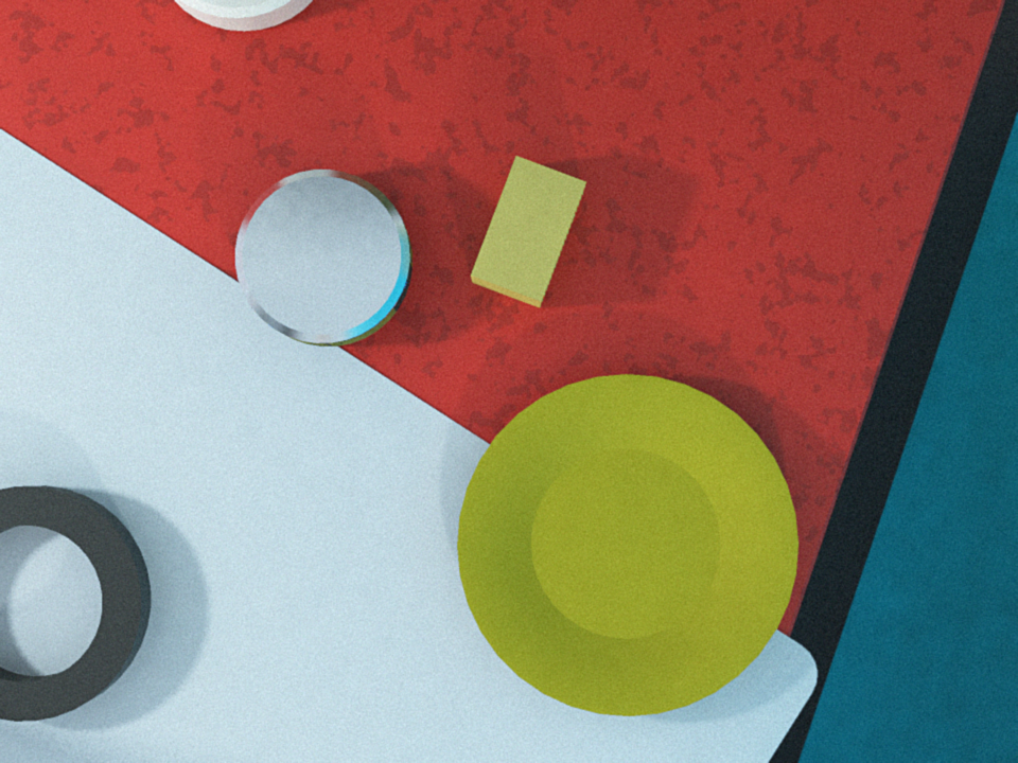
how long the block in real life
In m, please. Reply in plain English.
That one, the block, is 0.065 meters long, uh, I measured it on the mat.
The longest visible dimension of the block is 0.065 meters.
